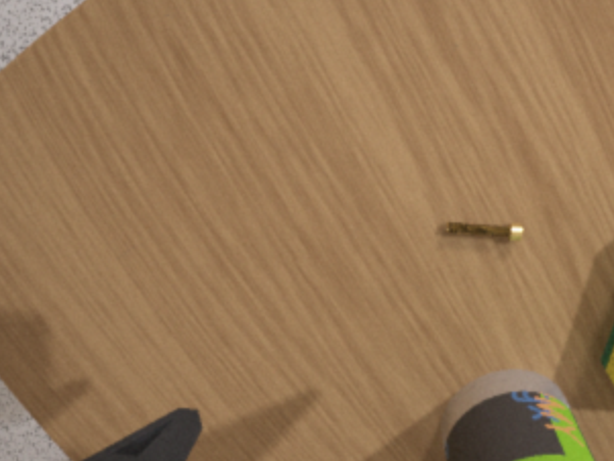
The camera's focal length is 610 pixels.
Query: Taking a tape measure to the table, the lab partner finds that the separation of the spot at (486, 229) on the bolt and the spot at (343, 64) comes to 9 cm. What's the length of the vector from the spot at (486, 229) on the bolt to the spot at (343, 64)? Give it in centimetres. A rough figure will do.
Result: 9 cm
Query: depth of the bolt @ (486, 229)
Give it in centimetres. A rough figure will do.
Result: 25 cm
